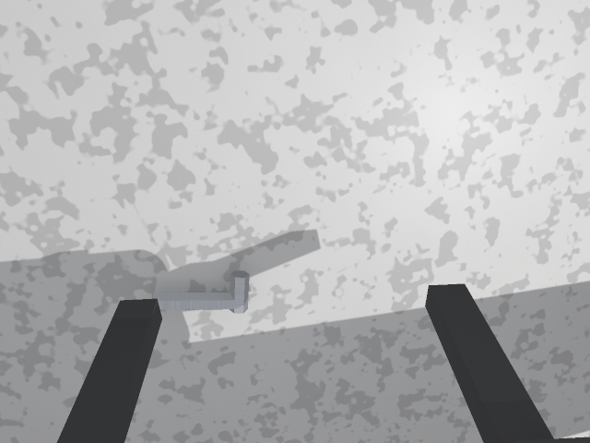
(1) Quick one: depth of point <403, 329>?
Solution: 235 mm
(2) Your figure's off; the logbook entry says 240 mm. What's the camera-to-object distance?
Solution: 240 mm
